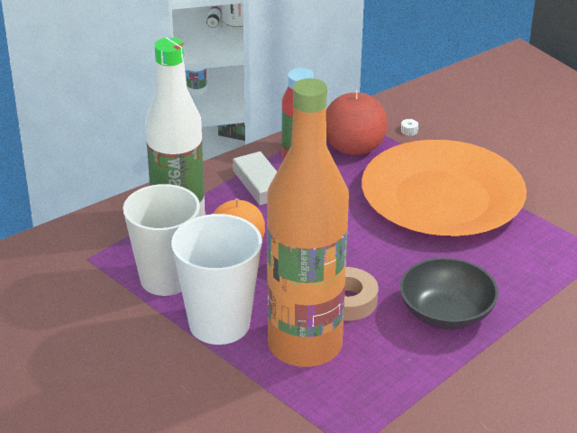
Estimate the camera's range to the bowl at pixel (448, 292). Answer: 1.38 metres
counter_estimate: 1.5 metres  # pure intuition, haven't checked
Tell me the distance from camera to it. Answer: 1.38 metres
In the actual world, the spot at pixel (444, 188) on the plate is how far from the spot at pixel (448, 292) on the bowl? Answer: 0.19 metres
